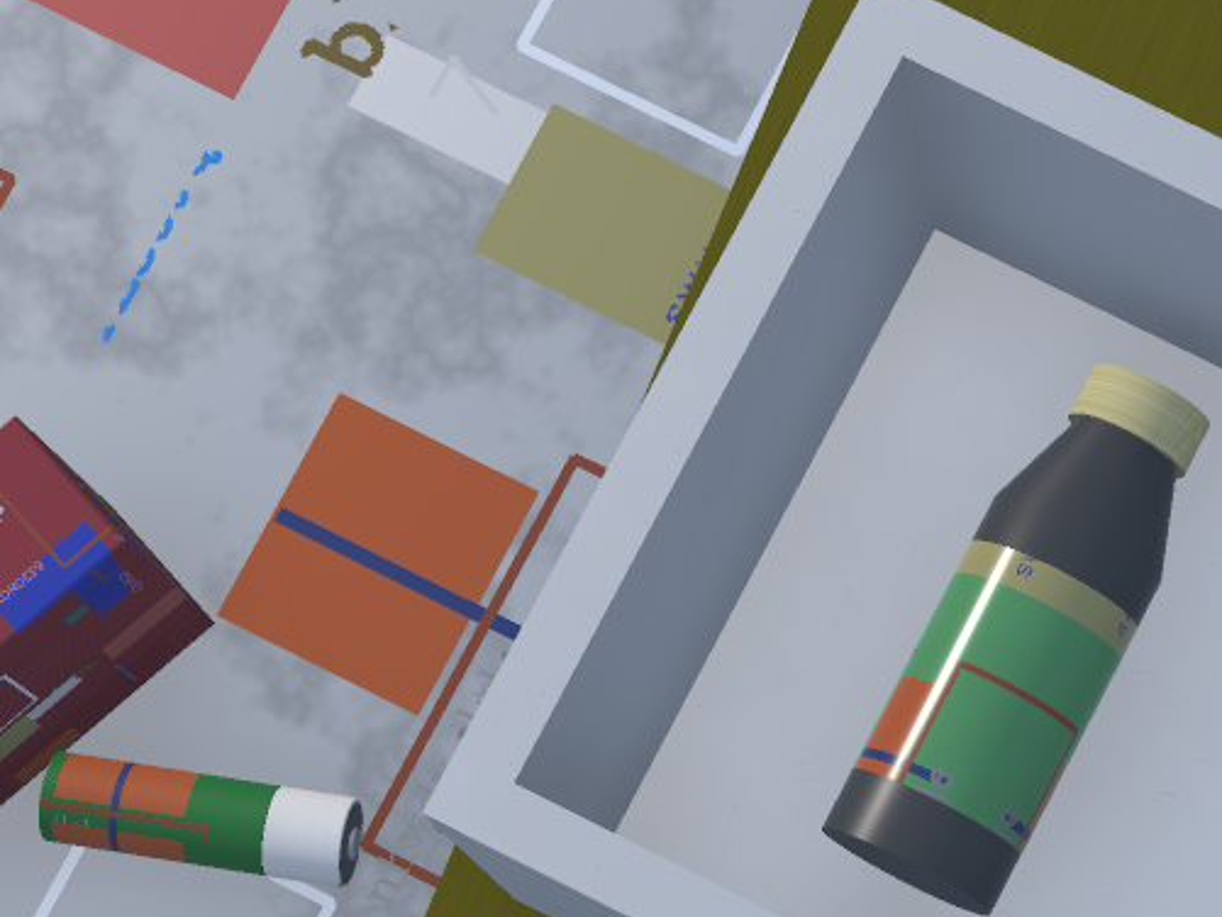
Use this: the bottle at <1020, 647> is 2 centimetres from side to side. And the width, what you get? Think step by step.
Physical span = 2.0 cm (from the question)
So the width is 2.0 cm.
